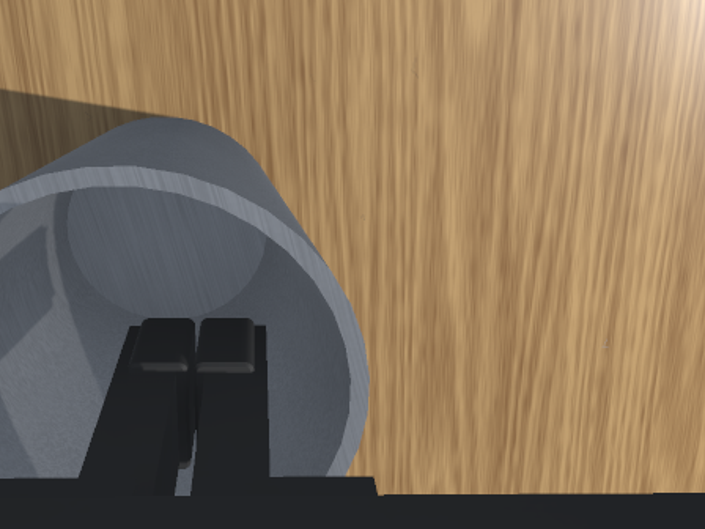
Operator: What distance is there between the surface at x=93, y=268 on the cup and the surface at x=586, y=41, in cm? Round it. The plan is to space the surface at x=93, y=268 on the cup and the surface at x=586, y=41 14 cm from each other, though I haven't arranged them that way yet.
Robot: It comes to 13 cm.
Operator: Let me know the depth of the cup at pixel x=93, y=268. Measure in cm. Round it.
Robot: 20 cm.
